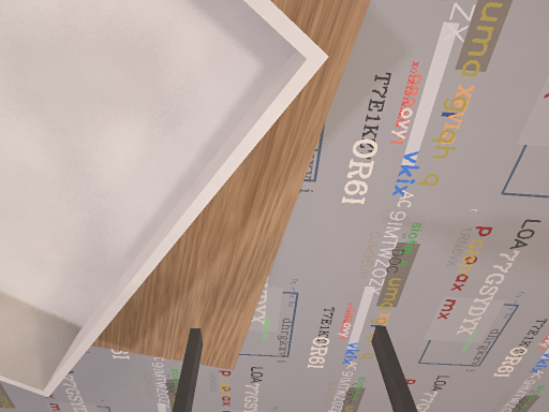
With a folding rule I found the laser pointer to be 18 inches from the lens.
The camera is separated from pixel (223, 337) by 12 inches.
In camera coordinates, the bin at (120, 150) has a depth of 8 inches.
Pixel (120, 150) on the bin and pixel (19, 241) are 5 inches apart.
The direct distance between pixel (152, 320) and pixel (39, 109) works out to 7 inches.
